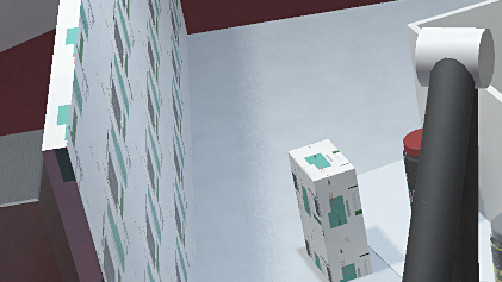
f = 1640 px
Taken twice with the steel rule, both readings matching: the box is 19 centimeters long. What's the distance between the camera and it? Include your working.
Physical size = 19.0 cm, as given
Edge pixels: (318, 143), (344, 281)
Apparent size = sqrt((344 - 318)^2 + (281 - 143)^2) = 140 px
Distance from the camera = focal length * physical size / apparent size = 1640 * 19.0 / 140 = 222.6 cm
